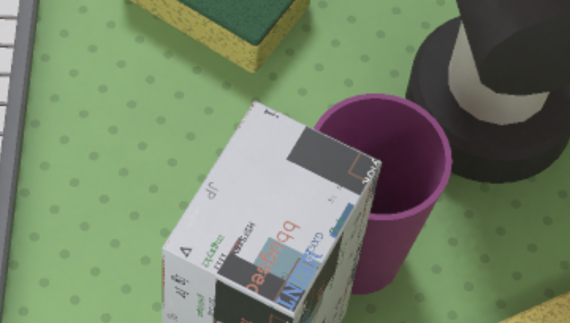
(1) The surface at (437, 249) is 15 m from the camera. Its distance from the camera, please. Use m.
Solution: It looks closer to 0.908 m, so I'd double-check that 15 m.
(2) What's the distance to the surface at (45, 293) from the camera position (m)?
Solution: Roughly 0.881 m
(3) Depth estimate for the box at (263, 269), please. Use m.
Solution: Roughly 0.706 m
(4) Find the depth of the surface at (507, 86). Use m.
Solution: Roughly 0.844 m
